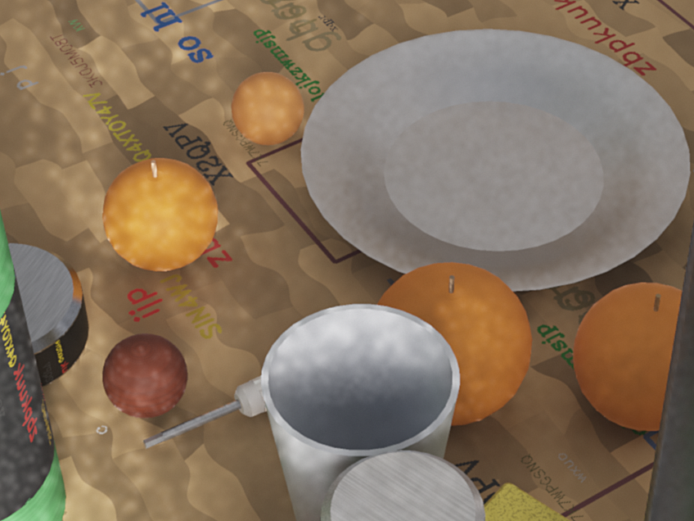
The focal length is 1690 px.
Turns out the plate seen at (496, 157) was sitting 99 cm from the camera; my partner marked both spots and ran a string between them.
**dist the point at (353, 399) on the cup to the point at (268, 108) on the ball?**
24.4 cm

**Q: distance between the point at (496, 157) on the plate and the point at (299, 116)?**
11.8 cm

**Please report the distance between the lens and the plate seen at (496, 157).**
99 cm

